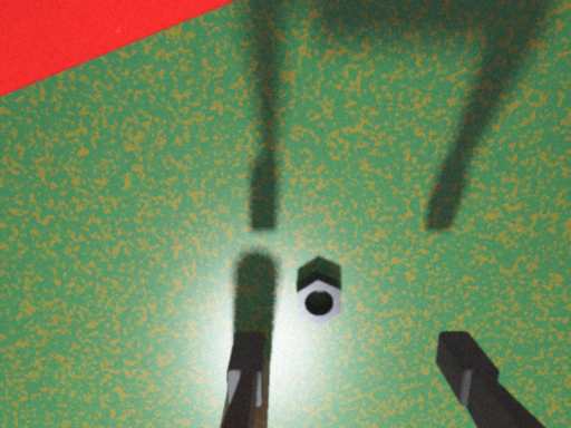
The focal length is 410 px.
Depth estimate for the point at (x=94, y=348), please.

Around 198 mm

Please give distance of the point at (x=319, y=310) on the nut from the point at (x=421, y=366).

Around 62 mm

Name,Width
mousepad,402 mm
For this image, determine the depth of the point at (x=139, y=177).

Around 176 mm

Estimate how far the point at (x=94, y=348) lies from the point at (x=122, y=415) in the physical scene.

Around 40 mm

